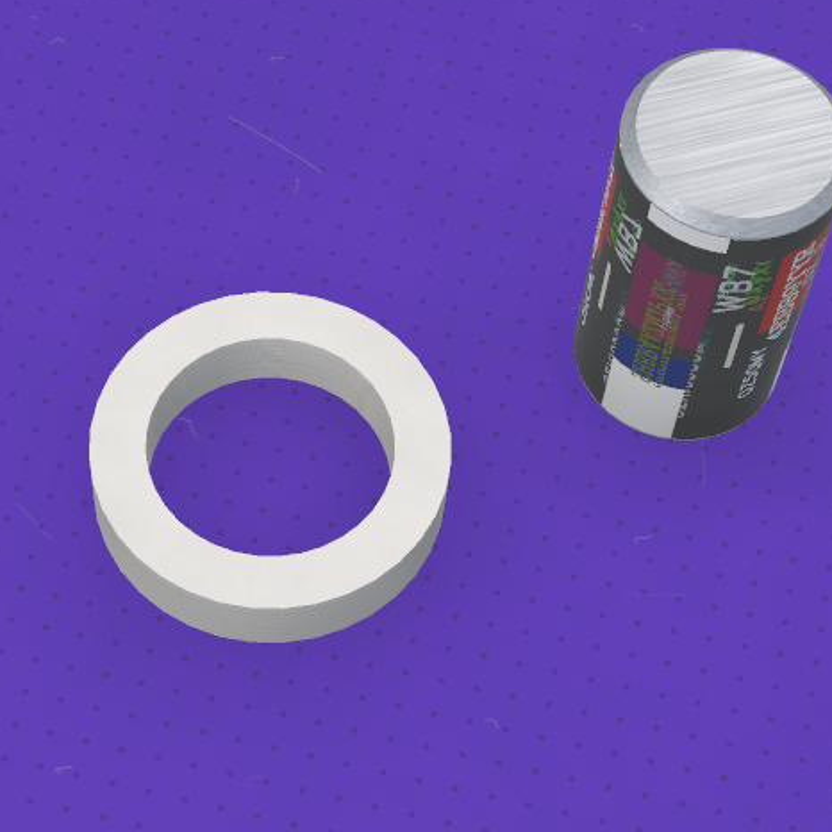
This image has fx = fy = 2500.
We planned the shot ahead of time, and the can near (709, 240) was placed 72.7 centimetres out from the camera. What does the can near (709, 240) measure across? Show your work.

Distance ~ 72.7 cm (as stated)
Edges: (601, 214), (813, 274)
Apparent size = sqrt((813 - 601)**2 + (274 - 214)**2) = 220 px
True size = distance * apparent size / focal length = 72.7 * 220 / 2500 = 6.4 cm
